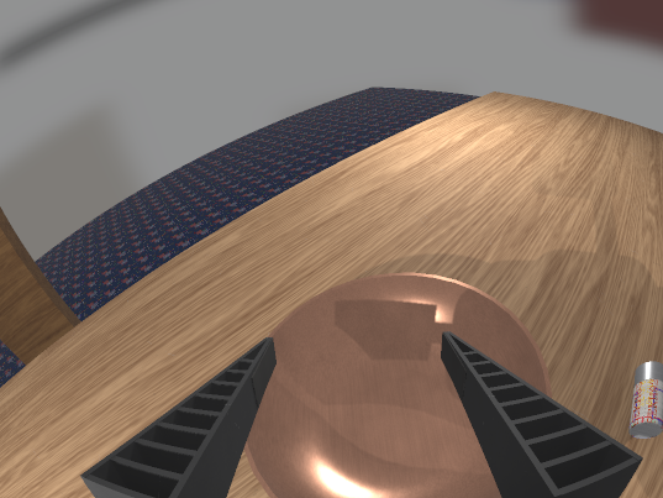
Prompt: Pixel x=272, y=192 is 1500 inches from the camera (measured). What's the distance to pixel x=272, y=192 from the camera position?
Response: Roughly 107.5 inches. The 1500 inches figure must have the wrong number or unit.

